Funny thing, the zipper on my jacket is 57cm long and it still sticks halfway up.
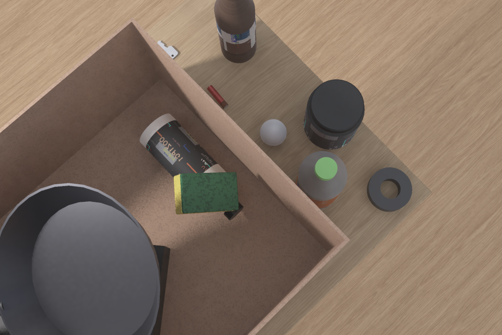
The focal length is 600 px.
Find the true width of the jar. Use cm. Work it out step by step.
Depth ≈ 87.7 cm
Edges: (308, 101), (358, 127)
Apparent size = sqrt((358 - 308)^2 + (127 - 101)^2) = 56 px
Physical size = depth * apparent size / focal length = 87.7 * 56 / 600 = 8.2 cm
